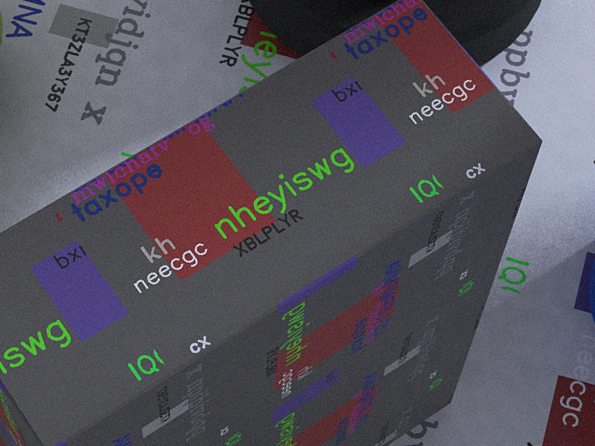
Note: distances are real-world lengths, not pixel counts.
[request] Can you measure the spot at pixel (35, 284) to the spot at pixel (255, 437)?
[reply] 4.5 inches
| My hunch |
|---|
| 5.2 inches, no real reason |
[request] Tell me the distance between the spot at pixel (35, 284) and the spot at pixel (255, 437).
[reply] 4.5 inches
